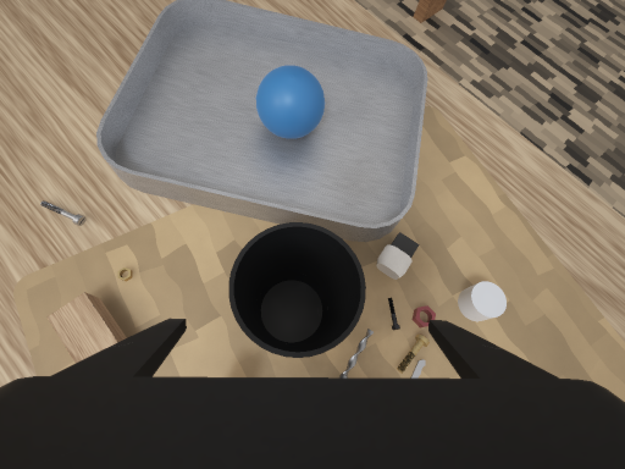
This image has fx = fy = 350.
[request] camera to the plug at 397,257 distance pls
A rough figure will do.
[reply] It's 30 centimeters away.
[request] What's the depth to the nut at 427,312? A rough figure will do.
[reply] Somewhere near 30 centimeters.
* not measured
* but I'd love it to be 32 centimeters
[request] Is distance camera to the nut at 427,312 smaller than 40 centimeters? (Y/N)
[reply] Y.
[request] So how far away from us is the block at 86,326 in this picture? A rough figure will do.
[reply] The block at 86,326 sits about 25 centimeters away.
